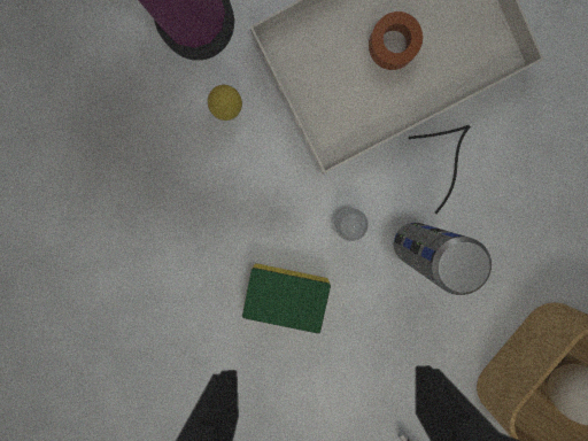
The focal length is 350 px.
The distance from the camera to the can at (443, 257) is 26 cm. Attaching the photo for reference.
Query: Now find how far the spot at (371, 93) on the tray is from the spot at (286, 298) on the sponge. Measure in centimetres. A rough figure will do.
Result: 22
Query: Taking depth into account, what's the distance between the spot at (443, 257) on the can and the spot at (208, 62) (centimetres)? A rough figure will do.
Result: 29
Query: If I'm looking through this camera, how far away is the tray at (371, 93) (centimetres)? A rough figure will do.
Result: 36
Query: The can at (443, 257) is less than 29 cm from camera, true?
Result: yes
